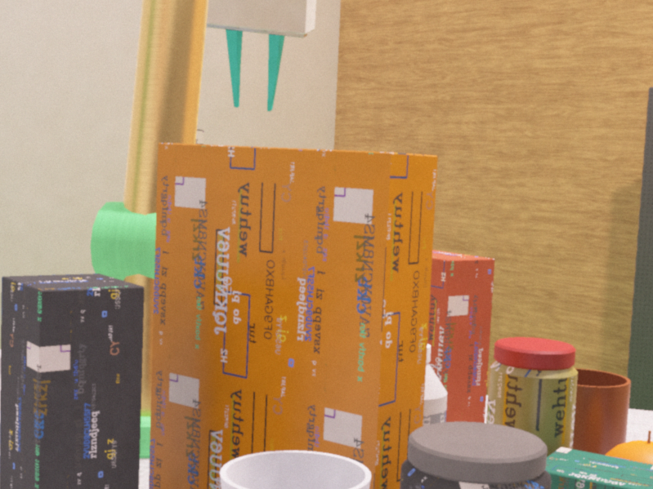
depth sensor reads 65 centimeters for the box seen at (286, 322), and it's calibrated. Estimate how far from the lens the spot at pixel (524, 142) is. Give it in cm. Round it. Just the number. 390
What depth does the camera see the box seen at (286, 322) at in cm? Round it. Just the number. 65
